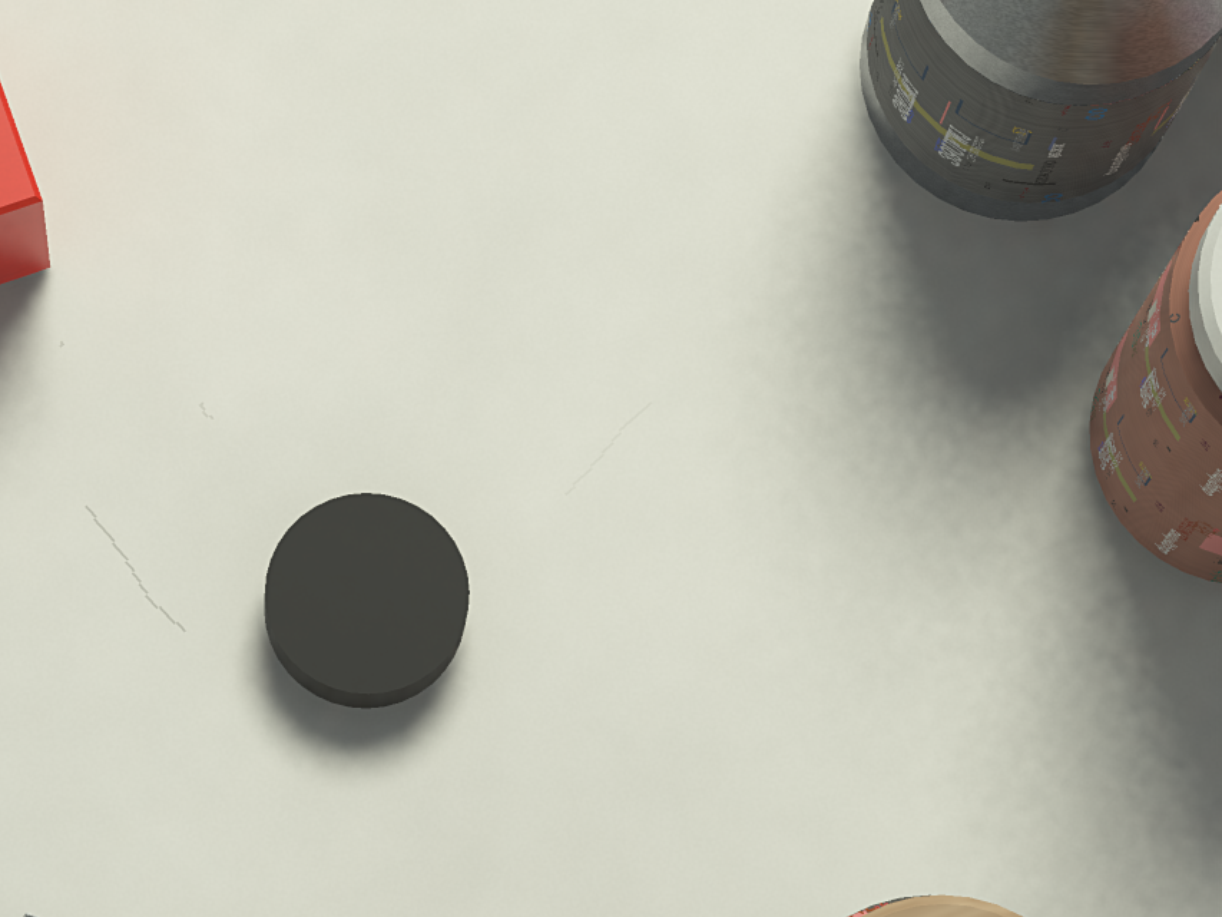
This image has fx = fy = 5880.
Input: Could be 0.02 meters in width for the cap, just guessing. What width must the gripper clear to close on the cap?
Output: 0.04 meters
